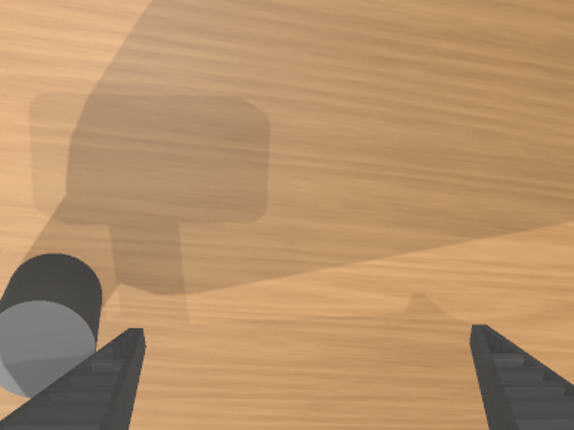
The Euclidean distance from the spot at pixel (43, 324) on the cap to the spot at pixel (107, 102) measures 5 cm.
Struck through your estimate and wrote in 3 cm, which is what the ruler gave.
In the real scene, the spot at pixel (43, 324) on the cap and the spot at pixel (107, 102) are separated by 3 cm, point to point.
